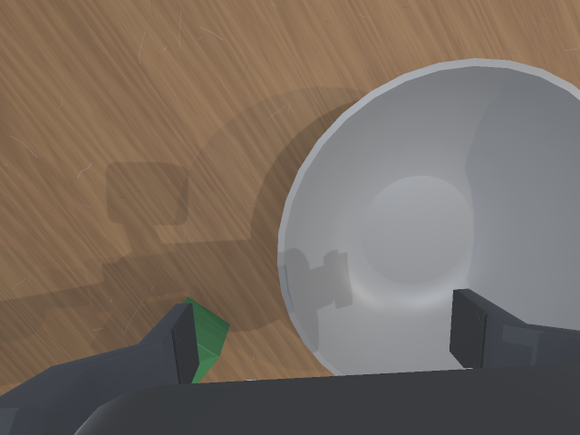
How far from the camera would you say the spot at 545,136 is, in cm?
Around 14.5 centimeters.
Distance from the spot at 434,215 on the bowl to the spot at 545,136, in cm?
Around 6.4 centimeters.
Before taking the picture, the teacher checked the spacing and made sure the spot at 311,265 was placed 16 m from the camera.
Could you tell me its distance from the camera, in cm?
That 16 m doesn't fit this picture. I'd estimate 16.3 centimeters.
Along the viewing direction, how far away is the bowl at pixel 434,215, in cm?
Around 17.8 centimeters.
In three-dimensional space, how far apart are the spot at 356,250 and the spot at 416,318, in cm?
Around 5.8 centimeters.
